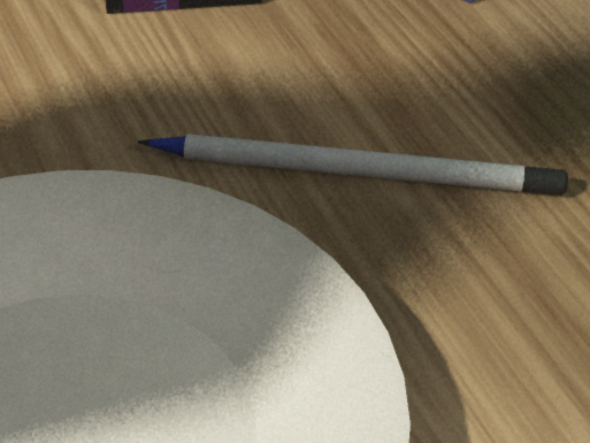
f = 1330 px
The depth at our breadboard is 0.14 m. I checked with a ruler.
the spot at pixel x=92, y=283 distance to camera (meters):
0.381
